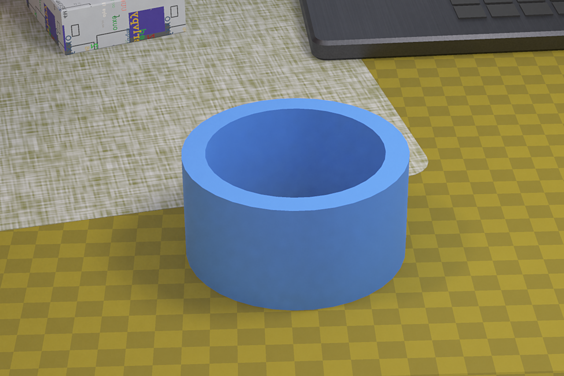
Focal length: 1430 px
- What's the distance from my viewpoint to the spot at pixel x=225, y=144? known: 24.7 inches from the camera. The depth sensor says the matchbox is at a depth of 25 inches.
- 24.7 inches.
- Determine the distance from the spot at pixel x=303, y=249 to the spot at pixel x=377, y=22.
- ~10.3 inches.
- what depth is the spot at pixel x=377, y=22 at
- ~31.5 inches.
